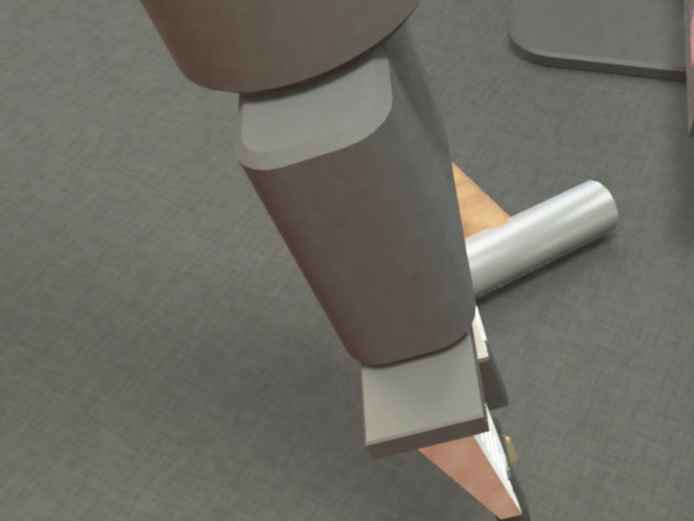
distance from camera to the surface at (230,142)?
53.6 cm, roughly.
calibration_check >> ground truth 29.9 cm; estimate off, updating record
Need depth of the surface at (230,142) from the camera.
The answer is 29.9 cm.
